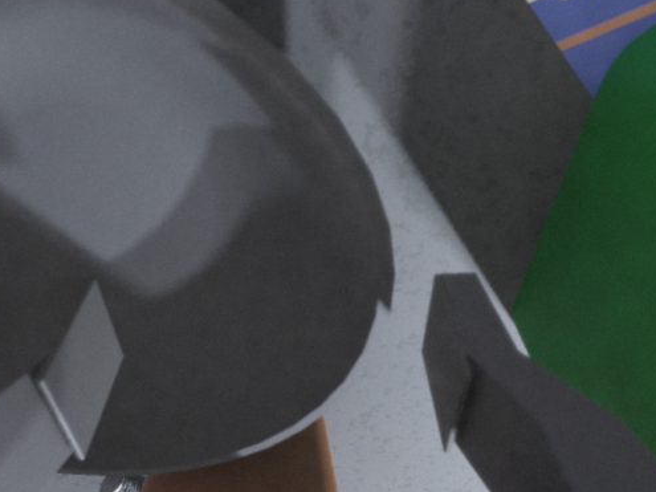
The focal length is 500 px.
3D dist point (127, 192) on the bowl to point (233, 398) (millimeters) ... 65
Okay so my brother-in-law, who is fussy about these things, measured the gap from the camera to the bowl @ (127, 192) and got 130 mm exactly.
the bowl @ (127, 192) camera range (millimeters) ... 130
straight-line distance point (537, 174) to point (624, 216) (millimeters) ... 29
